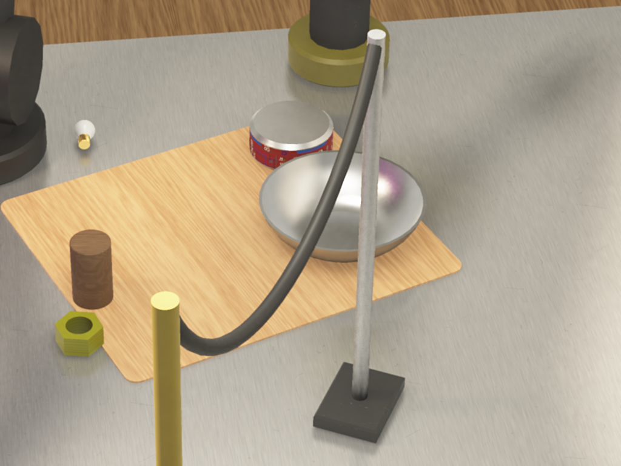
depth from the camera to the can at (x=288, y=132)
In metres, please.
2.23

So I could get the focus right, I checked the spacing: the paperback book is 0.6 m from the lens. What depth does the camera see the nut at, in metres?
2.03

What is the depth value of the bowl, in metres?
2.15

